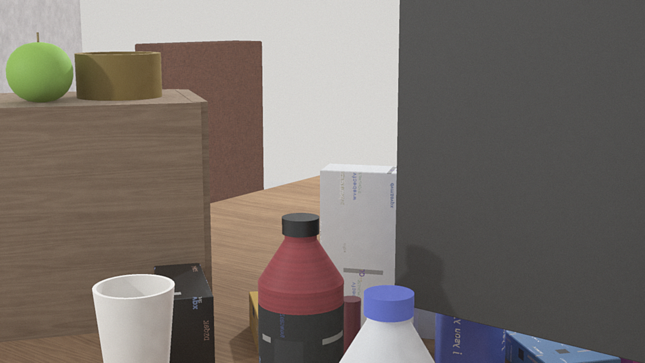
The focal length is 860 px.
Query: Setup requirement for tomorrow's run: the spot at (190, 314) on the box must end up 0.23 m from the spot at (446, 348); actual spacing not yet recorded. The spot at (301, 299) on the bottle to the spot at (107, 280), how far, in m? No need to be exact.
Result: 0.18 m
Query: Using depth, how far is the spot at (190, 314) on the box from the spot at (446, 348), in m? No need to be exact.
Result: 0.24 m
